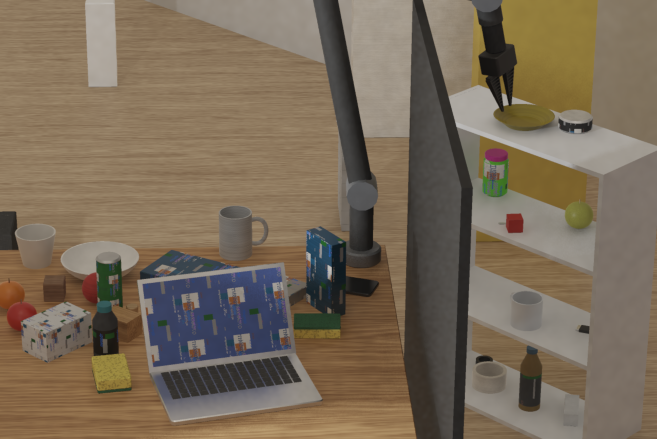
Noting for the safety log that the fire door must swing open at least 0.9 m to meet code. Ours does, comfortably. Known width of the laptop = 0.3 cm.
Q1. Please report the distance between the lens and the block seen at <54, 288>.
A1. 4.6 m

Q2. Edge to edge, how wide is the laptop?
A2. It looks closer to 0.3 m, so I'd double-check that 0.3 cm.

